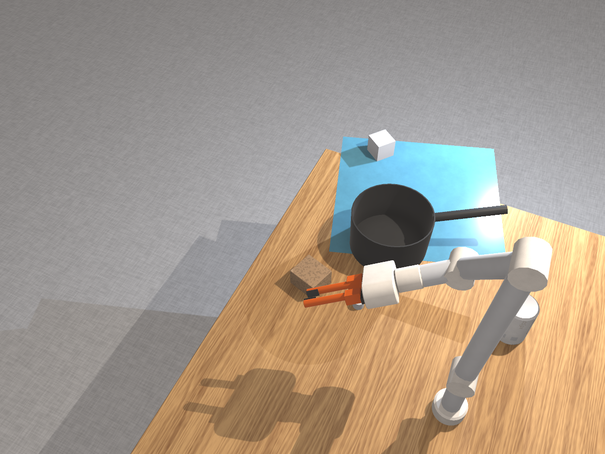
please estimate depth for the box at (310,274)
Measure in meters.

1.4

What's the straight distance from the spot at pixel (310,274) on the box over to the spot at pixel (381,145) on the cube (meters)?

0.48

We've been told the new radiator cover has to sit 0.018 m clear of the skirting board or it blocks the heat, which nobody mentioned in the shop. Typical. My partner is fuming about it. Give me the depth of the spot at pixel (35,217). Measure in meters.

2.59

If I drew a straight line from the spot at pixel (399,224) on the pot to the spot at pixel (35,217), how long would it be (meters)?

1.74

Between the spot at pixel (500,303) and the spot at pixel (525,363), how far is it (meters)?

0.49

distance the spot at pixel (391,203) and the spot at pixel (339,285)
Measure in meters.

0.48

